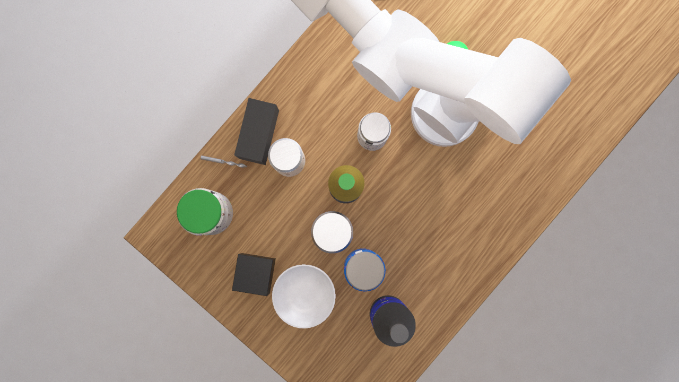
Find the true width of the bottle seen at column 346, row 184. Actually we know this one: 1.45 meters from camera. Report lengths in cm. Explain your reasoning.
Distance = 145.0 cm, as given
Edge pixels: (328, 184), (364, 184)
Size in pixels = 364 - 328 = 36 px
Focal length ~ 770 px
True size = distance * size in pixels / focal length = 145.0 * 36 / 770 = 6.8 cm
